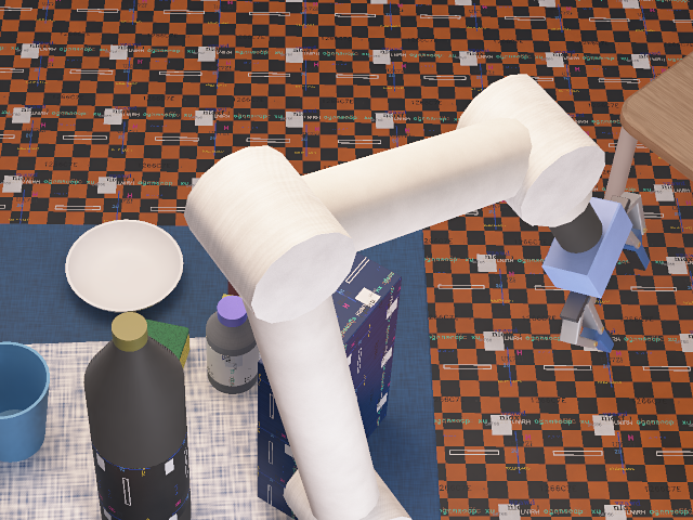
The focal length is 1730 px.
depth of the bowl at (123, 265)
Around 1884mm
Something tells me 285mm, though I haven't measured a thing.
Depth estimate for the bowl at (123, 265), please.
Around 1884mm
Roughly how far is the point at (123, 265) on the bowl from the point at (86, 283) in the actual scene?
Around 48mm
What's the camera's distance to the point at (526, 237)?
Around 2994mm
